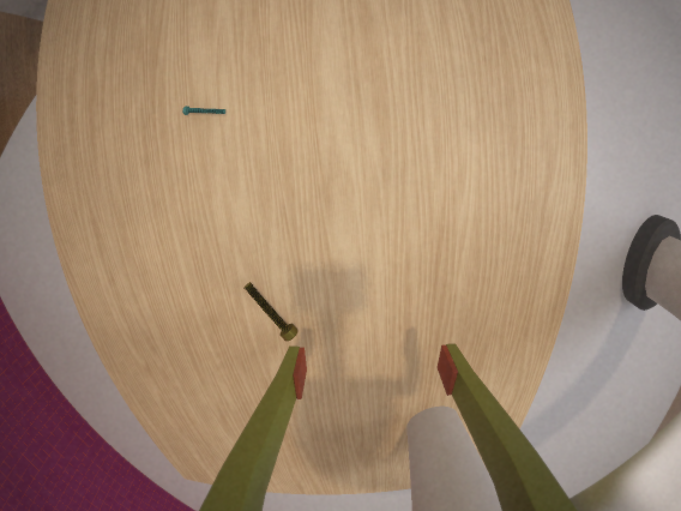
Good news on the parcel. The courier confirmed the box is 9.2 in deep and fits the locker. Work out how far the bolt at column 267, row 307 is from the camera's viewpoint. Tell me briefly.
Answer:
The depth of the bolt at column 267, row 307 is 6.8 in.
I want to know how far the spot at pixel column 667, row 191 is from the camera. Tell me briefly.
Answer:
The range from the camera to the spot at pixel column 667, row 191 is 5.7 in.
